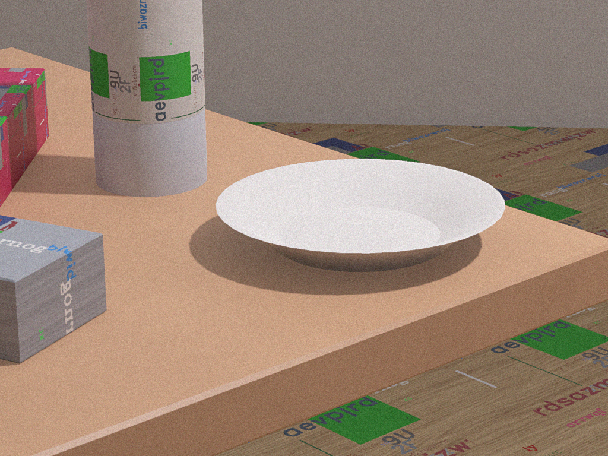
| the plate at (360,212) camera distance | 95 cm |
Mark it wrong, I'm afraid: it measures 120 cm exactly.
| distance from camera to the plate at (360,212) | 120 cm |
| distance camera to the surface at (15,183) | 127 cm |
